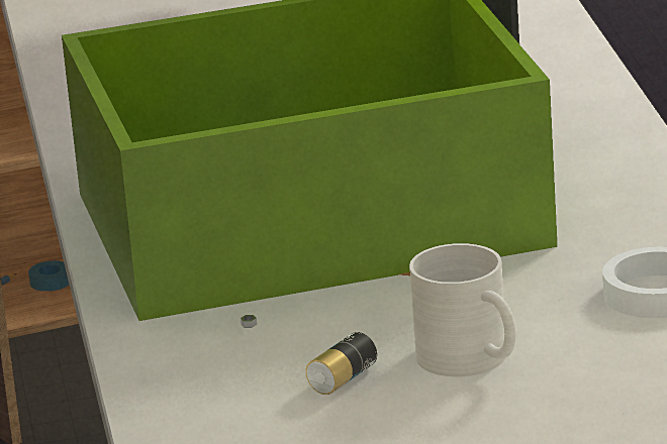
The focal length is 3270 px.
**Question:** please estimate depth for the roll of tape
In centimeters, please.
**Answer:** approximately 291 centimetres

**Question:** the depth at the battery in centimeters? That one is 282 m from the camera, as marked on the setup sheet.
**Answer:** Roughly 282 centimetres. The 282 m figure must have the wrong number or unit.

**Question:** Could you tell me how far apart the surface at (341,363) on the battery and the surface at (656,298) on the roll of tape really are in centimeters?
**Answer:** approximately 30 centimetres

